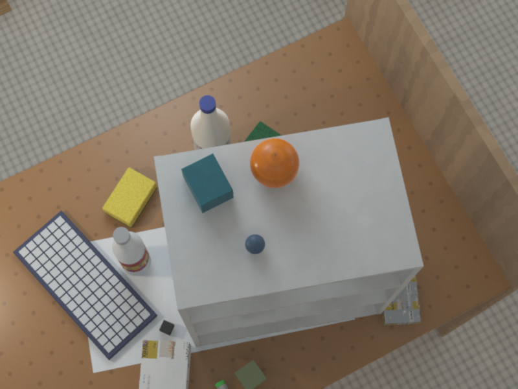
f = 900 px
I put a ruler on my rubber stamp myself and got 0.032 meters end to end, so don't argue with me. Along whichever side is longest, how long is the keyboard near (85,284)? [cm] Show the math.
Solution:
Depth ≈ 183.1 cm
Edges: (37, 231), (132, 337)
Size in pixels = √((132 - 37)² + (337 - 231)²) = 142 px
Actual size = depth × size in pixels / focal length = 183.1 × 142 / 900 = 28.9 cm
